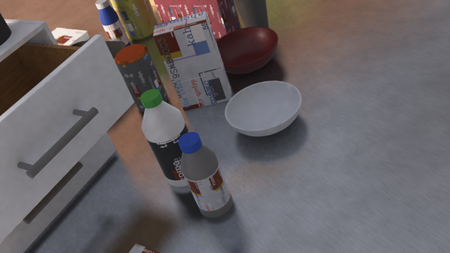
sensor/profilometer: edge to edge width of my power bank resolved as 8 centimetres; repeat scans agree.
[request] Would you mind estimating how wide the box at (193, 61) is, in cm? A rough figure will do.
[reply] around 10 centimetres
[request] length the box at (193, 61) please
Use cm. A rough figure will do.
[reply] around 17 centimetres
